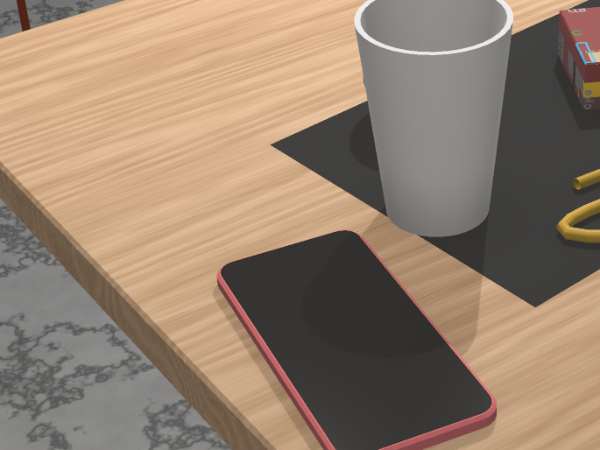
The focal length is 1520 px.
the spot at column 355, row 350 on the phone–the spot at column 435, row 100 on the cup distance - 0.12 metres.
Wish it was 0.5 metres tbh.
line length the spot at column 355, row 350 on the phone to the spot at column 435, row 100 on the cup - 0.12 metres.
